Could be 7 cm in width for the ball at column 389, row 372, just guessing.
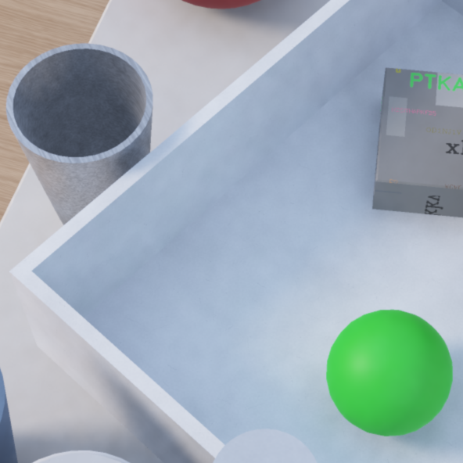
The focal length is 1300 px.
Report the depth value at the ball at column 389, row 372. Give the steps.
Physical size ≈ 5.5 cm
Edge pixels: (326, 373), (452, 373)
Apparent size = 452 - 326 = 126 px
Depth = focal length · physical size / apparent size = 1300 · 5.5 / 126 = 56.7 cm
